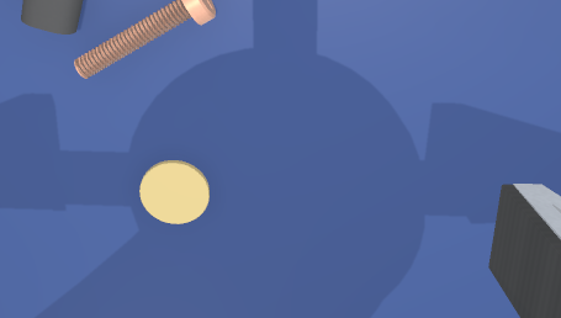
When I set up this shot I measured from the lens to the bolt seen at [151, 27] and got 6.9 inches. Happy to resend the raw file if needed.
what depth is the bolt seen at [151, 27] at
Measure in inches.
6.9 inches
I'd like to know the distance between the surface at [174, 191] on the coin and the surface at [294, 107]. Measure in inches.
~1.6 inches
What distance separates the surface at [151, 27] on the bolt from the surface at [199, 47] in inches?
~0.6 inches
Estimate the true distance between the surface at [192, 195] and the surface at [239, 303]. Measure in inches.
~1.6 inches
